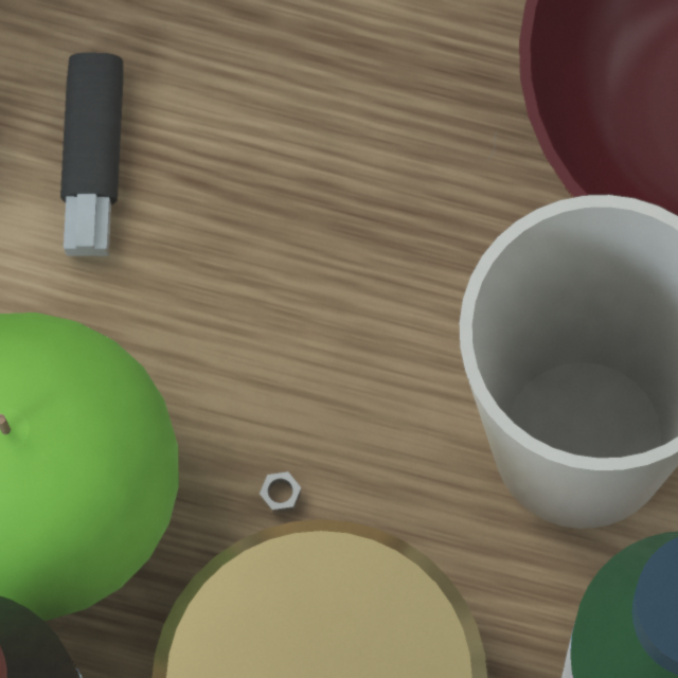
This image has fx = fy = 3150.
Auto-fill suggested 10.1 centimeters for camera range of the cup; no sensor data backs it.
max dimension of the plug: 5.7 centimeters
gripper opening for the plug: 1.5 centimeters
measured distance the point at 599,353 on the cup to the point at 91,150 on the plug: 14.9 centimeters
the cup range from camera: 84.5 centimeters
